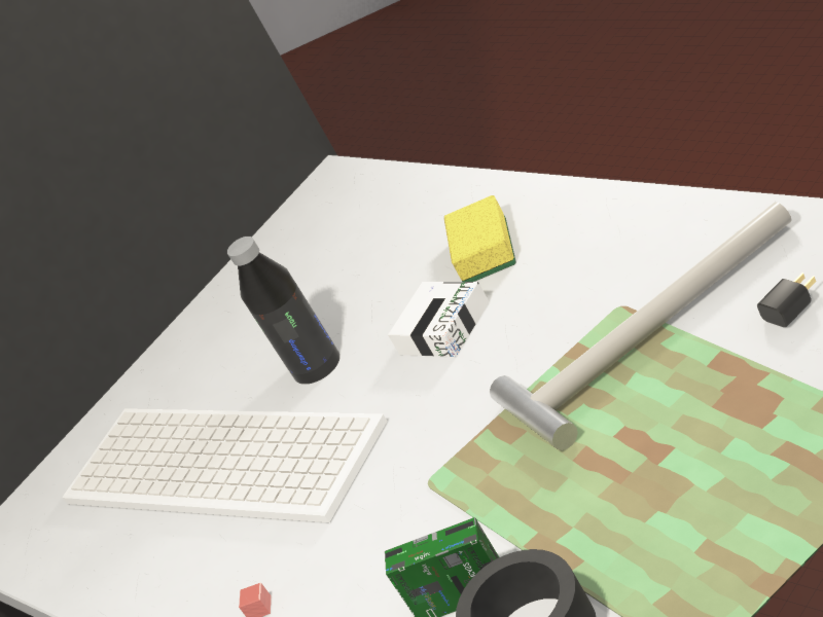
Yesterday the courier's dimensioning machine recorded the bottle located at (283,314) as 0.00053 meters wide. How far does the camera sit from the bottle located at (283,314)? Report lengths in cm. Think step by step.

0.00053 meters can't be right, so I'll go by the picture.
Real span ≈ 5.5 cm
Endpoints: (257, 323), (302, 295)
Span in the image = sqrt((302 - 257)^2 + (323 - 295)^2) = 53 px
Focal length ≈ 1600 px
Distance = focal length * real span / span in the image = 1600 * 5.5 / 53 = 166.0 cm
